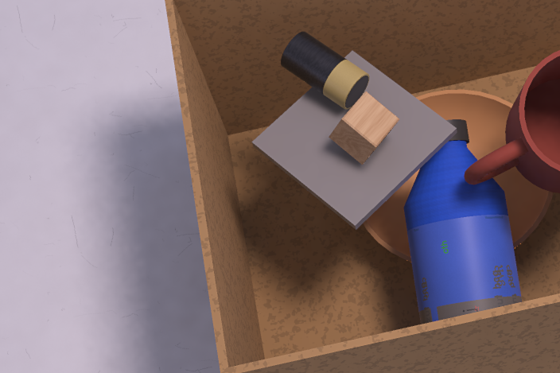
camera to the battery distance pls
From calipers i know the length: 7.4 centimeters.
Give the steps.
Physical size ≈ 7.4 cm (given)
Edge pixels: (287, 45), (361, 94)
Size in the image = sqrt((361 - 287)^2 + (94 - 45)^2) = 89 px
Focal length ≈ 1500 px
Distance from the camera = focal length * physical size / size in the image = 1500 * 7.4 / 89 = 124.7 cm
